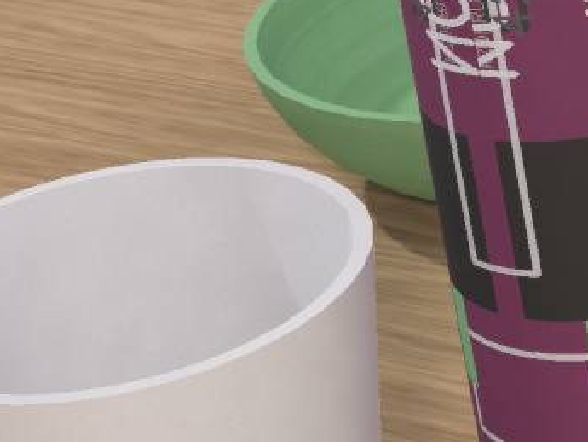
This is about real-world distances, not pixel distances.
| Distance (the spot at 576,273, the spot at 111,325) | 82 mm |
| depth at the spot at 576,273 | 582 mm |
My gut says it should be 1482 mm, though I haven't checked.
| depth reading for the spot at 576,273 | 582 mm |
